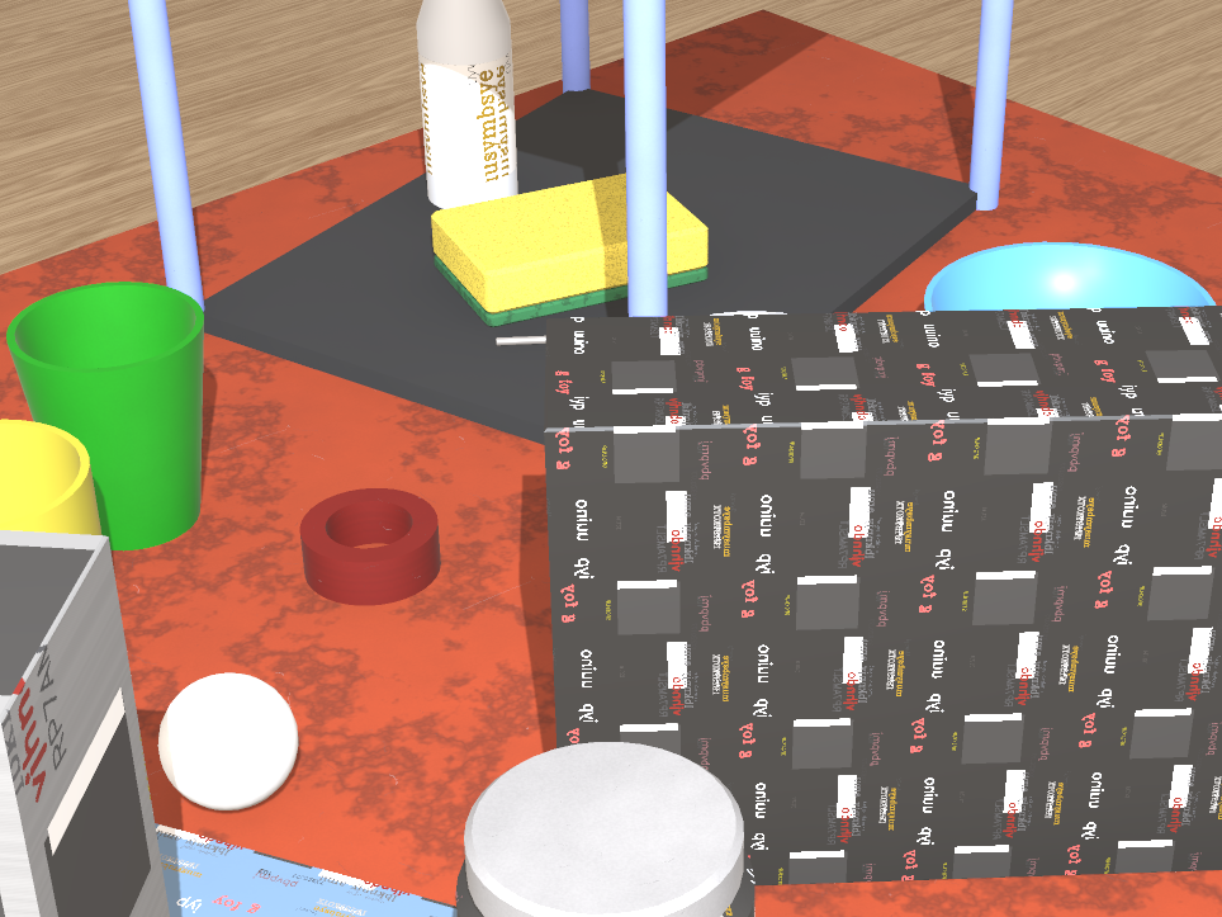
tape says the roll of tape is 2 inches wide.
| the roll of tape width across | 2 inches |
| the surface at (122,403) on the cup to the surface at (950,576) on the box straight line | 13.5 inches |
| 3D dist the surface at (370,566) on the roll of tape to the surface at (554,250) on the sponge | 9.1 inches |
